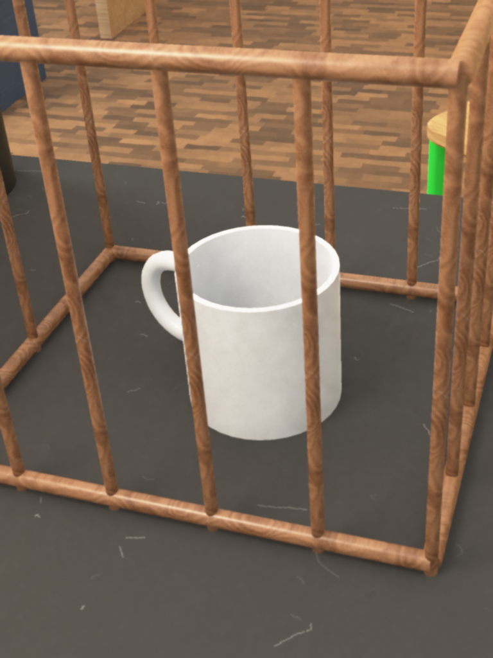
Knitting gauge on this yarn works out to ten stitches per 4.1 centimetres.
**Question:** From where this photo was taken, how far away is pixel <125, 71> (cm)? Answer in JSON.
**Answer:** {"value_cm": 317.8}

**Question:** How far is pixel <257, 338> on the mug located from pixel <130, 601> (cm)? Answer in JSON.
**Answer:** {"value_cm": 12.7}

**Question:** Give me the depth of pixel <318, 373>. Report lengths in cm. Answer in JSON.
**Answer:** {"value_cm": 37.5}

